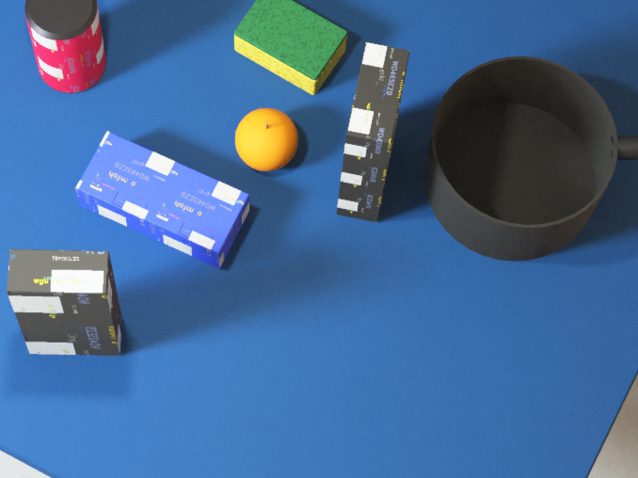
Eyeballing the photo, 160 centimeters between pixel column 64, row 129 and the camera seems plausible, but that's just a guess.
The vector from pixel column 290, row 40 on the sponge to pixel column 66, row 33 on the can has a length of 22 centimeters.
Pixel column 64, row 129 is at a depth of 178 centimeters.
